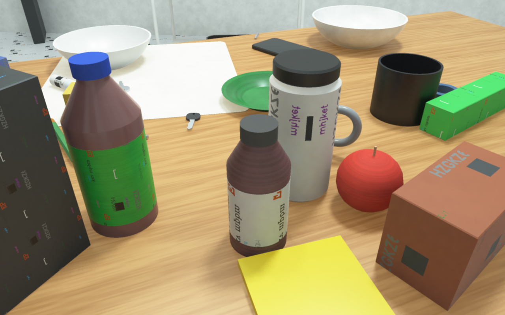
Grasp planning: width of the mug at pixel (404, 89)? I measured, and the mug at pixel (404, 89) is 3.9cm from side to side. 3.9cm
